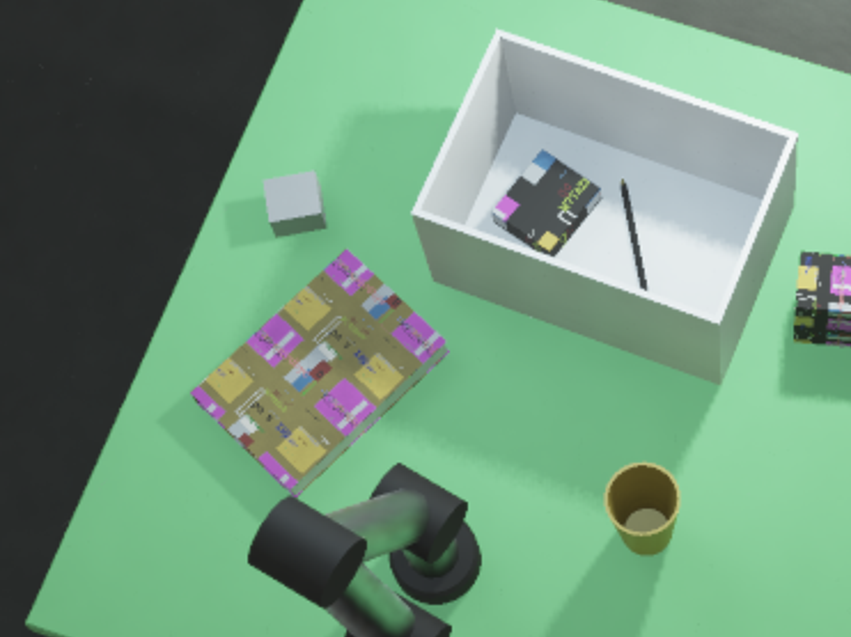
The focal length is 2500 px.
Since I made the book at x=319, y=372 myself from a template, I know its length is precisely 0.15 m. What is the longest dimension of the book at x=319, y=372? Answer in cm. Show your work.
Physical span ~ 15.0 cm, as given
No estimate is needed, so the answer is 15.0 cm.
